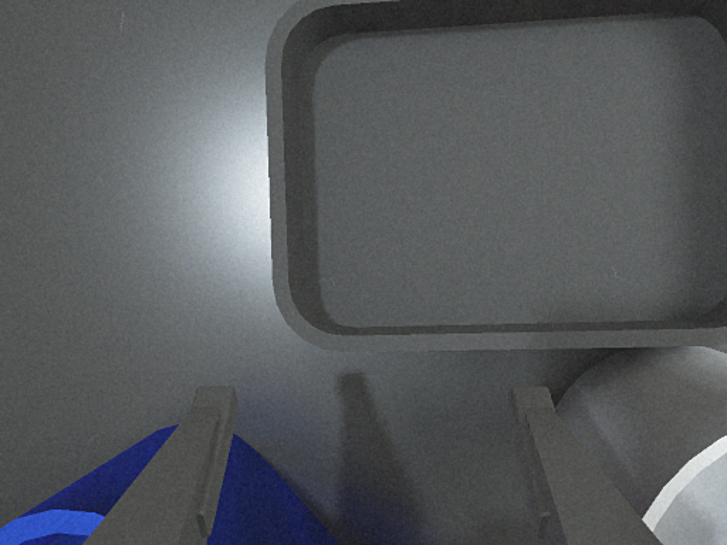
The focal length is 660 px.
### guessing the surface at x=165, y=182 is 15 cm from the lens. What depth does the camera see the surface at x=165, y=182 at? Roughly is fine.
25 cm

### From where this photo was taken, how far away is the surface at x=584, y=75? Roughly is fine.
23 cm

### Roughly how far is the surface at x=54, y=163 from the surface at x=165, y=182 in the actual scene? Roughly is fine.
5 cm

